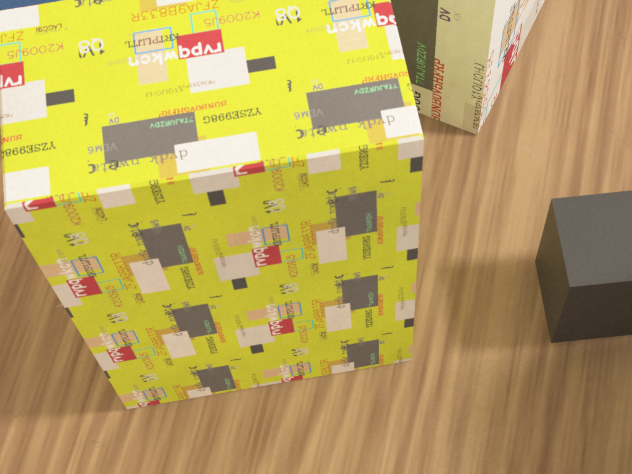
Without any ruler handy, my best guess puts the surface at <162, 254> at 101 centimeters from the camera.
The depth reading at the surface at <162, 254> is 30.7 centimeters.
